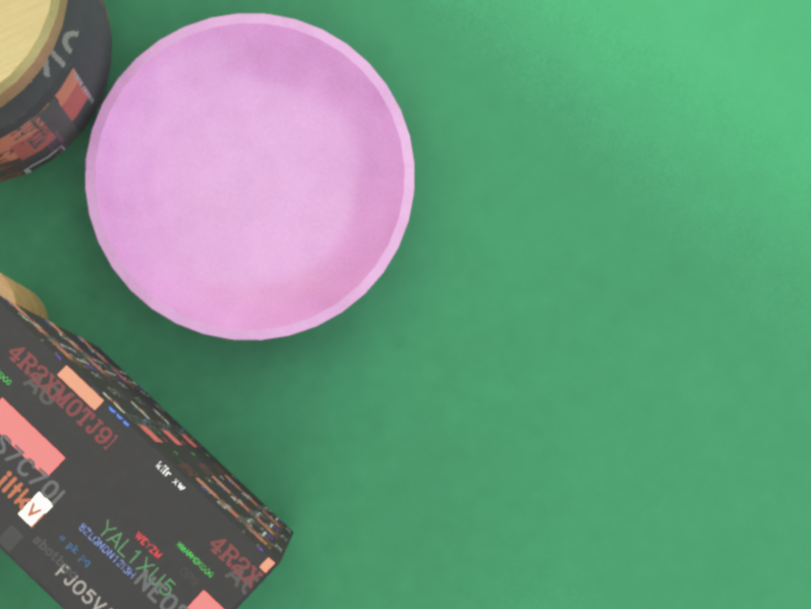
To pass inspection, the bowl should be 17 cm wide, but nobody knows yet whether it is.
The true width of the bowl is 9.9 cm.
